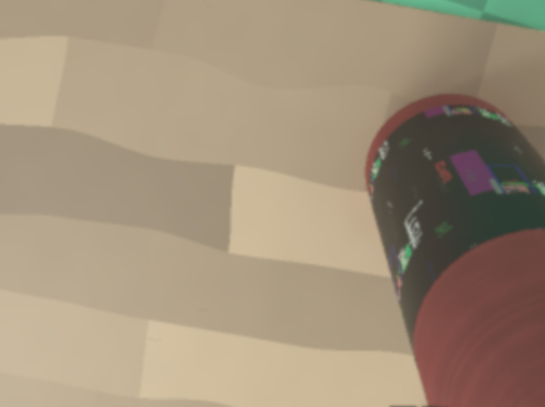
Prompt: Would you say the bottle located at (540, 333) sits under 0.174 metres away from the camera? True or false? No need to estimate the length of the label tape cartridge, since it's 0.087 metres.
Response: false

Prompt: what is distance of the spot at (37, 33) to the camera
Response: The distance from the camera to the spot at (37, 33) is 0.338 metres.

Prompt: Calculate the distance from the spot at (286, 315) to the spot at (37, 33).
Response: Straight-line distance, the spot at (286, 315) to the spot at (37, 33): 0.163 metres.

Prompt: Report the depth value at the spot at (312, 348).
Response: The range from the camera to the spot at (312, 348) is 0.397 metres.

